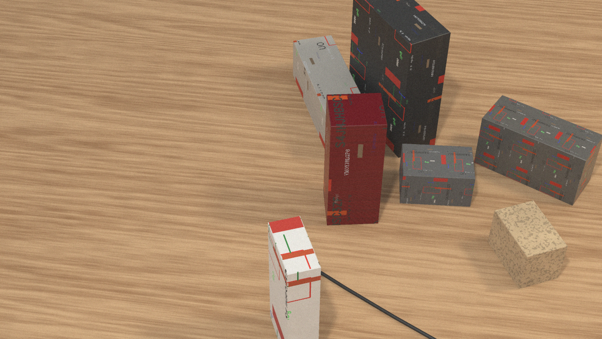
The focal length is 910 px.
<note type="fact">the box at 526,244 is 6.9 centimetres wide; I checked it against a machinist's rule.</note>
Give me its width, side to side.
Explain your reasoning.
True size = 6.9 cm, as given
Answer: 6.9 cm
